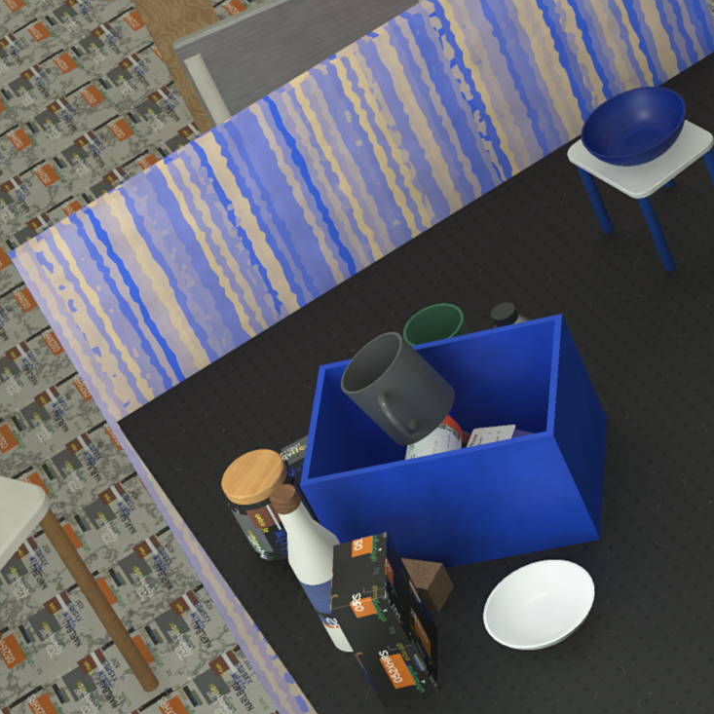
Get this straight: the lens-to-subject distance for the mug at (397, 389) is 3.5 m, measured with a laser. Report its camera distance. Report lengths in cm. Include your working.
Depth ≈ 350.0 cm, as given
There's nothing to calculate: the depth is 350.0 cm.
